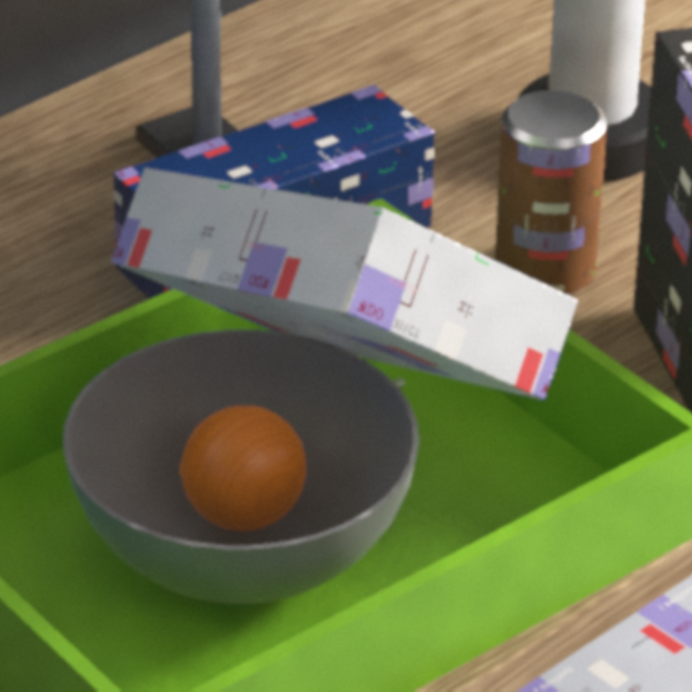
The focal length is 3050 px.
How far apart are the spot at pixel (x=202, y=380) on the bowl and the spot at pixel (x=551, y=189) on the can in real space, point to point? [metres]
0.27
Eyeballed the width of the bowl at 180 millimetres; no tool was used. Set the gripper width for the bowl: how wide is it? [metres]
0.19
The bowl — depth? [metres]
1.8
